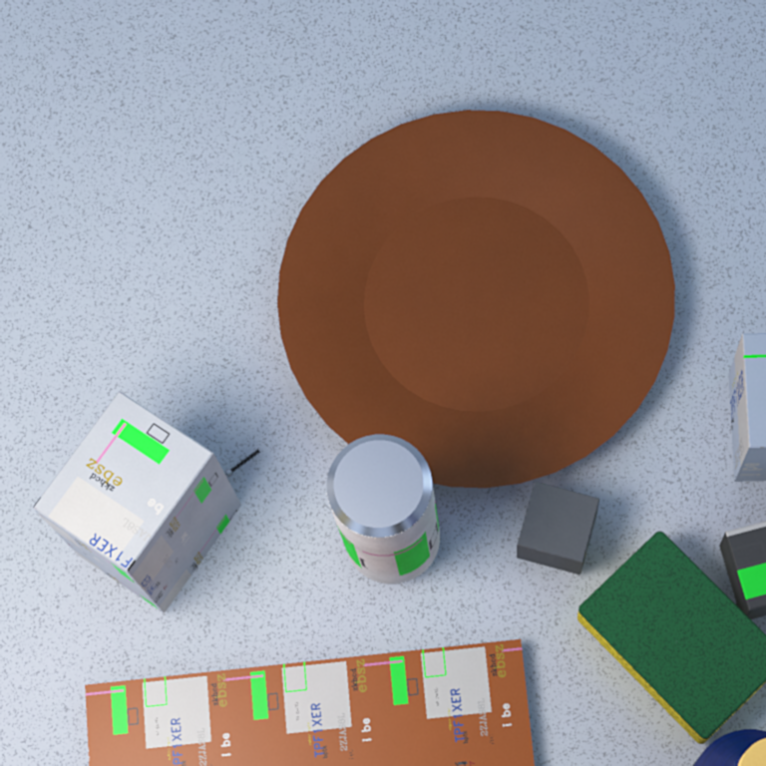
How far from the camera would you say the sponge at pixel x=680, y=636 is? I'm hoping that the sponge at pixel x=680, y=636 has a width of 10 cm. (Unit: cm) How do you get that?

Physical span ≈ 6.7 cm
Opposite edges: (636, 680), (723, 593)
Apparent span = √((723 - 636)² + (680 - 593)²) = 123 px
Focal length ≈ 2180 px
Distance = focal length × physical span / apparent span = 2180 × 6.7 / 123 = 118.7 cm
